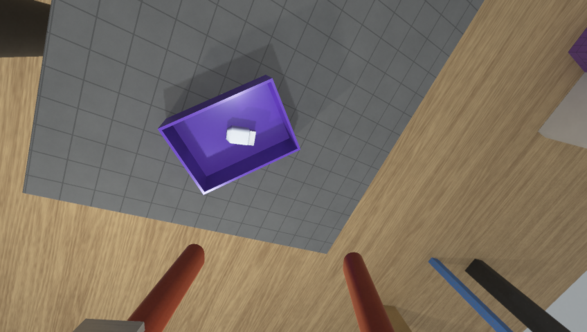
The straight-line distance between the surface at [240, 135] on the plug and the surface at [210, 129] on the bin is 1.8 inches.
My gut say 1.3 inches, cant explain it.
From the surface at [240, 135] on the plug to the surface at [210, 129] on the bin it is 1.8 inches.
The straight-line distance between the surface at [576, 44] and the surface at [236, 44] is 83.3 inches.
